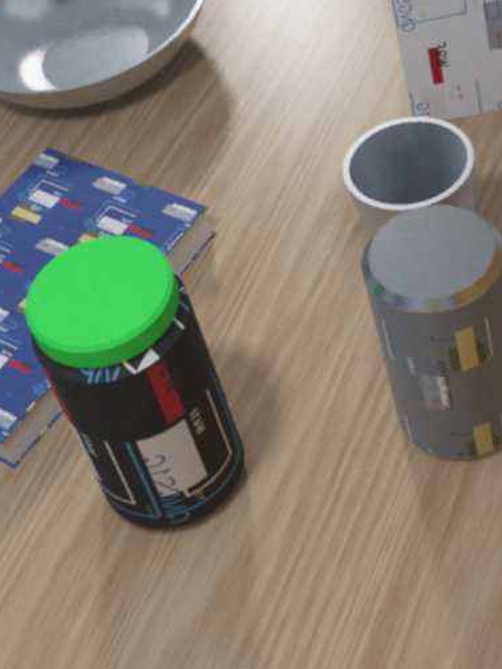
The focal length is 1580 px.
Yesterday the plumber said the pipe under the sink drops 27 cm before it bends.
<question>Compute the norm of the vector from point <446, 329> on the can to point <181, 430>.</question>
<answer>My estimate is 13.5 cm.</answer>
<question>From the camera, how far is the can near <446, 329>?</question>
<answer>About 72.1 cm from the camera.</answer>
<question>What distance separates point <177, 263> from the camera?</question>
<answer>It's about 92 cm away.</answer>
